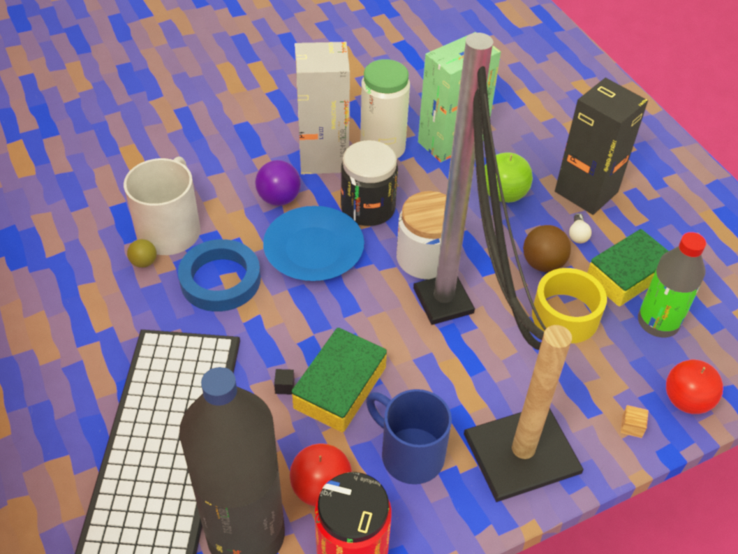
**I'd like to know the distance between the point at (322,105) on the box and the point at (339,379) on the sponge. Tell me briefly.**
I get 0.417 m.

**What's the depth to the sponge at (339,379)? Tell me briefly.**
Looks like 1.135 m.

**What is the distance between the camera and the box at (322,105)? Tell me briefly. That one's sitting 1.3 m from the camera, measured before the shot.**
I'll go with the given 1.3 m.

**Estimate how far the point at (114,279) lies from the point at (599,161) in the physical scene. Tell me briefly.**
It comes to 0.69 m.

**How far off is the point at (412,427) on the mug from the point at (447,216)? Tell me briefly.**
It comes to 0.258 m.

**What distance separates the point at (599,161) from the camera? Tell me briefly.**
1.288 m.

